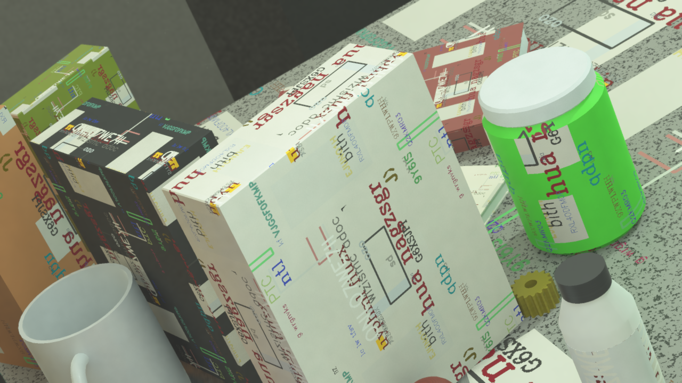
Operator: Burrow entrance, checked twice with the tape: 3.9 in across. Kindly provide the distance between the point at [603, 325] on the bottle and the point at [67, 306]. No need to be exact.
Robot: 17 in.
